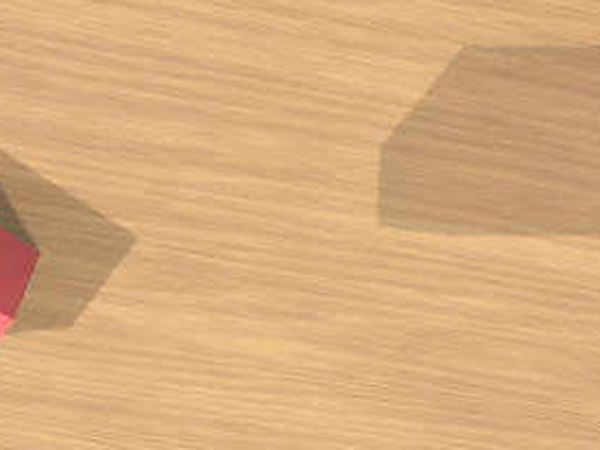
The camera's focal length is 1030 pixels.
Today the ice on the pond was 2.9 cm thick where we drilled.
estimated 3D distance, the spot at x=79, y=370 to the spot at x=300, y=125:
7.2 cm
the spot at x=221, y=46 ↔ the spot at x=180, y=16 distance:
1 cm
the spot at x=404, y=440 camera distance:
23.1 cm
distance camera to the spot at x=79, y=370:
21.9 cm
